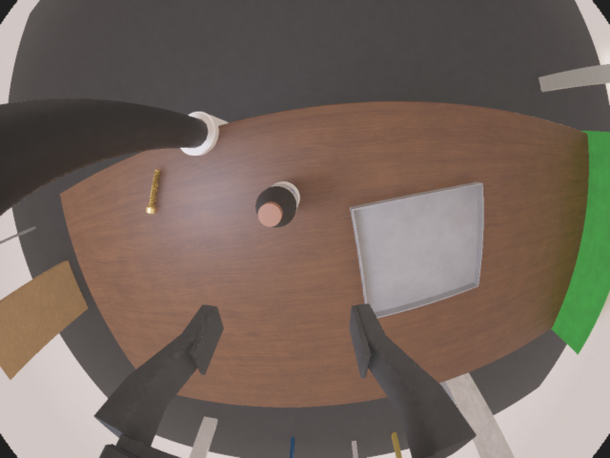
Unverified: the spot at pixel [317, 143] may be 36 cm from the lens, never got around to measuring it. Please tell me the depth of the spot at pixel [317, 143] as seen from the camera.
40.9 cm.
